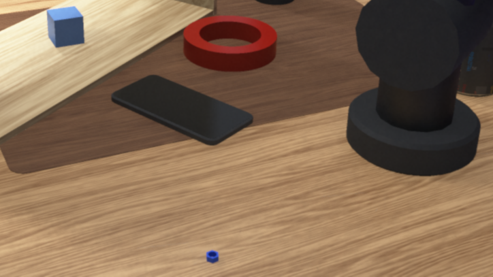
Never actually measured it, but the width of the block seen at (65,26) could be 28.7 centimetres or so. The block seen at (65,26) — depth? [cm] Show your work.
True span ≈ 4.3 cm
Edges: (48, 29), (83, 24)
Span in pixels = √((83 - 48)² + (29 - 24)²) = 35 px
Focal length ≈ 870 px
Distance = focal length · true span / span in pixels = 870 · 4.3 / 35 = 106.9 cm
